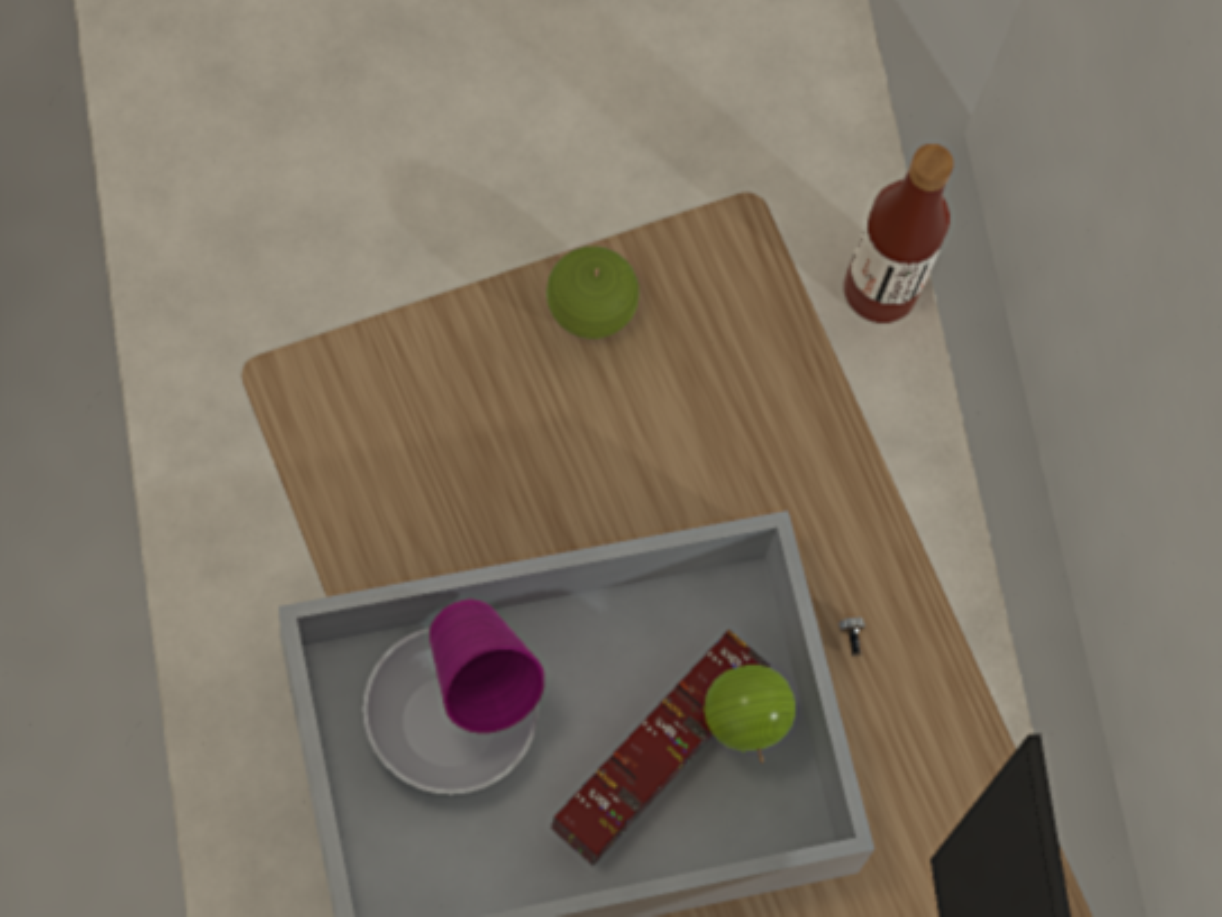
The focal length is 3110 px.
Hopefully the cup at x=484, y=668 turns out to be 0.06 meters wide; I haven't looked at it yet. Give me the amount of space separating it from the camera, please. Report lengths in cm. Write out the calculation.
Actual size ≈ 9.5 cm
Edges: (434, 620), (521, 721)
Size in pixels = √((521 − 434)² + (721 − 620)²) = 133 px
Distance from the camera = focal length × actual size ÷ size in pixels = 3110 × 9.5 ÷ 133 = 222.1 cm
